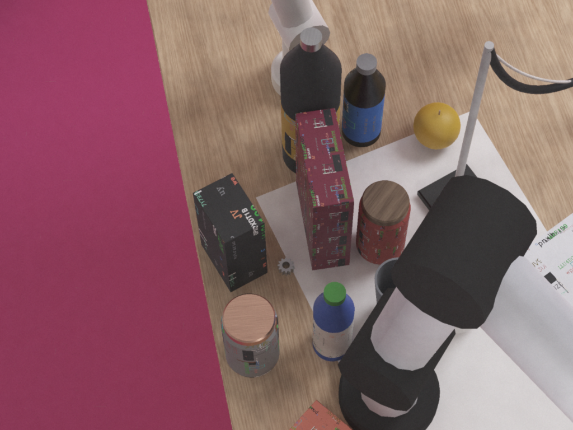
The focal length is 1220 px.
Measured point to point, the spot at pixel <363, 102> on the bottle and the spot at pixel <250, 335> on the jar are 41 centimeters apart.
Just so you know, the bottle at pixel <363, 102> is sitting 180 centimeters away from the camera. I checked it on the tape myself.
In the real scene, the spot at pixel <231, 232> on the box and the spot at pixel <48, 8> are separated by 166 centimeters, point to point.
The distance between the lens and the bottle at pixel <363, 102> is 180 centimeters.
